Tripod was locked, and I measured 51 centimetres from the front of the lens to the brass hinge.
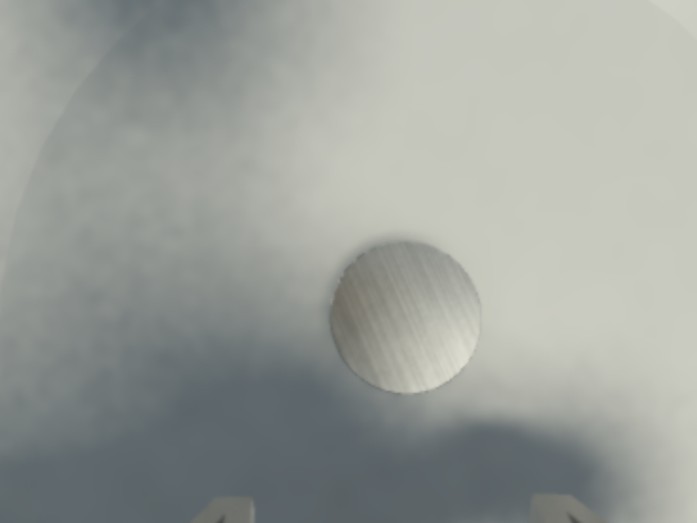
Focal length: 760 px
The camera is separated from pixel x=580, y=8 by 13 centimetres.
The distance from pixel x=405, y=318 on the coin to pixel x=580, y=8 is 6 centimetres.
